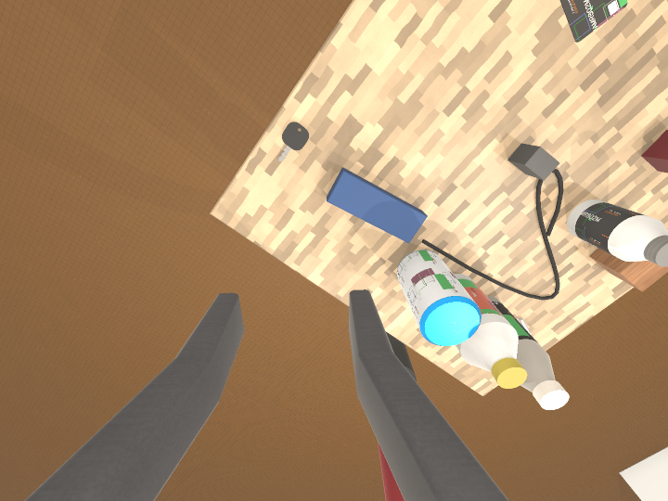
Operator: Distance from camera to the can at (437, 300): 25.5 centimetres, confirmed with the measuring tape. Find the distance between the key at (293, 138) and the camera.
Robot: about 28.5 centimetres
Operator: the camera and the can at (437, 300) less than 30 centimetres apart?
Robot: yep
